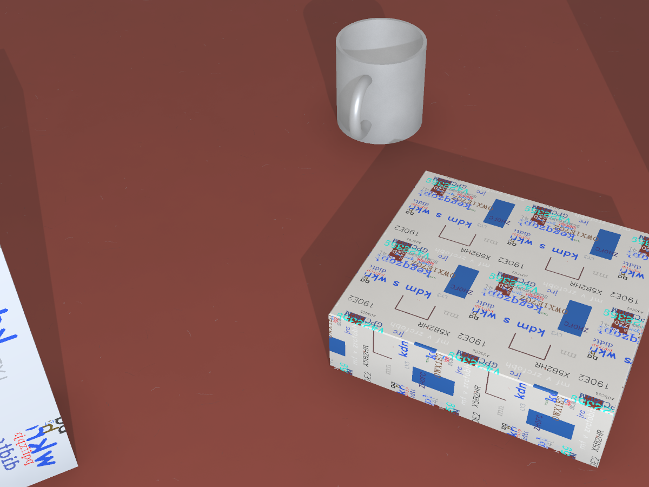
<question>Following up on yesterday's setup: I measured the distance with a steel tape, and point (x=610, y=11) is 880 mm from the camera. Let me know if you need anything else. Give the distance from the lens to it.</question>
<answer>880 mm</answer>
